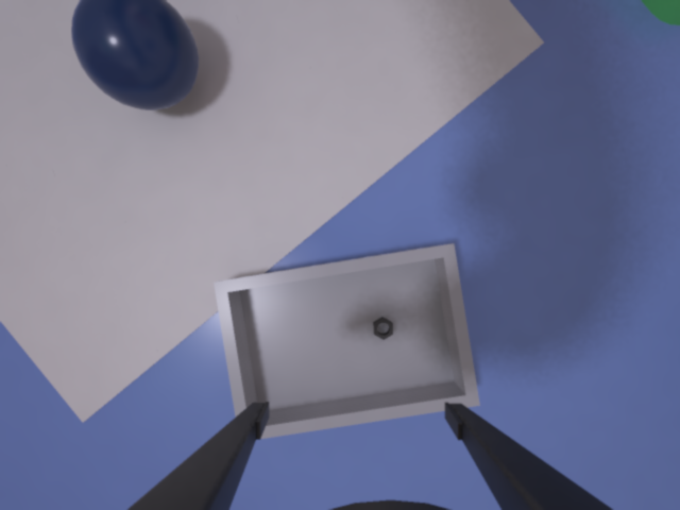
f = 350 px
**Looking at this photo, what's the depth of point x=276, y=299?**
24.4 cm

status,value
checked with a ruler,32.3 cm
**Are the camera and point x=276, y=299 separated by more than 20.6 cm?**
yes

